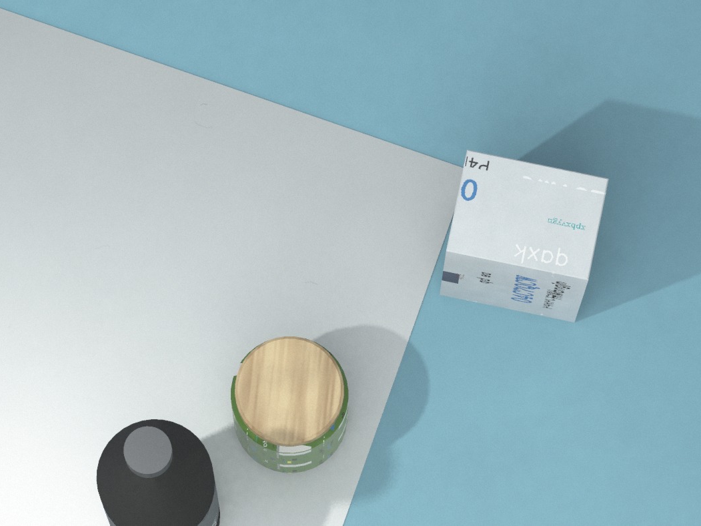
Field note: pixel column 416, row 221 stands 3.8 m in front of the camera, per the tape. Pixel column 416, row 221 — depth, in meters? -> 3.8 m.
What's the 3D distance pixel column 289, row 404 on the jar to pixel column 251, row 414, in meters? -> 0.03 m.
